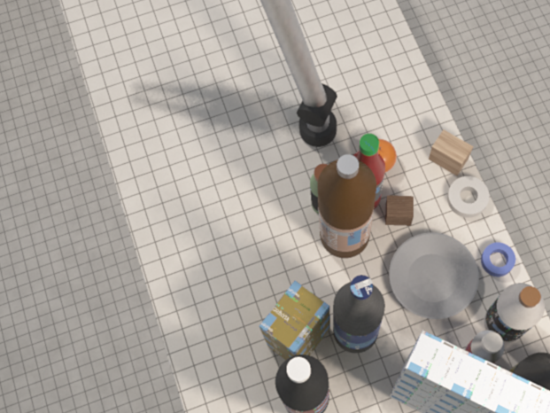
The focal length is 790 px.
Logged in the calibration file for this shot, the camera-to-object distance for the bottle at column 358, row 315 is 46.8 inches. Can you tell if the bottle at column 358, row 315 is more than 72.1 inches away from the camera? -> no
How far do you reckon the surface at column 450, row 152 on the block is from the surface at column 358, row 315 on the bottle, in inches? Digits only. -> 17
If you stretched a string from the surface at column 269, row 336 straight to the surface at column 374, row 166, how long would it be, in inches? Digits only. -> 13.1
